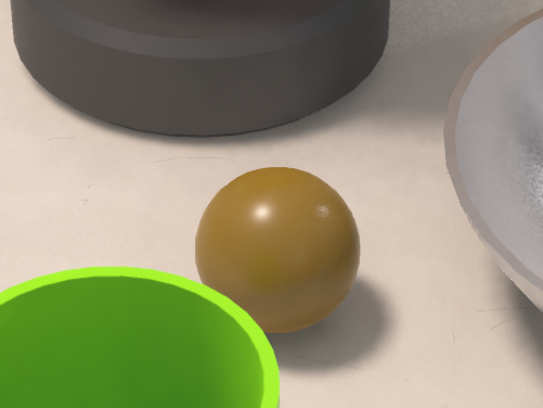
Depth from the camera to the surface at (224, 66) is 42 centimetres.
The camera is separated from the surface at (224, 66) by 42 centimetres.
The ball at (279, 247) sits 36.8 centimetres from the camera.
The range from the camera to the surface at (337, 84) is 43.7 centimetres.
